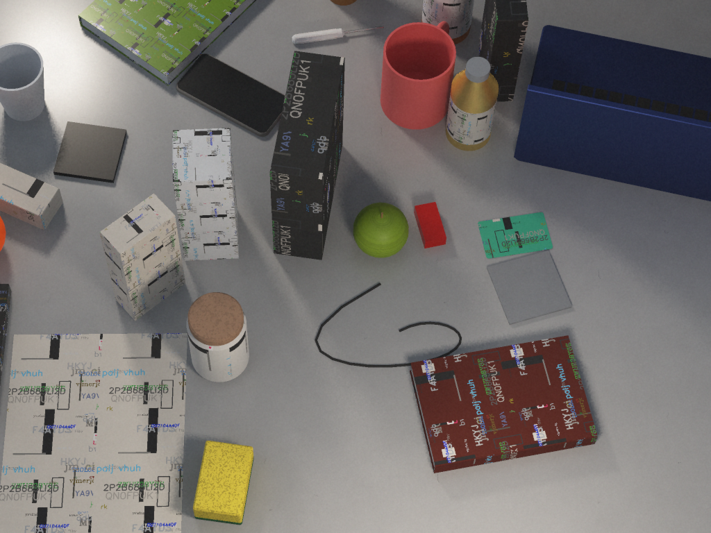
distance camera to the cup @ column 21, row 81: 2.08 m.
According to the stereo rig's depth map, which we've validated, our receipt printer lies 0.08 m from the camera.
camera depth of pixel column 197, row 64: 2.11 m.
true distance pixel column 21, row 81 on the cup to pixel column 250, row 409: 0.55 m.
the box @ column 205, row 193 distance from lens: 1.84 m.
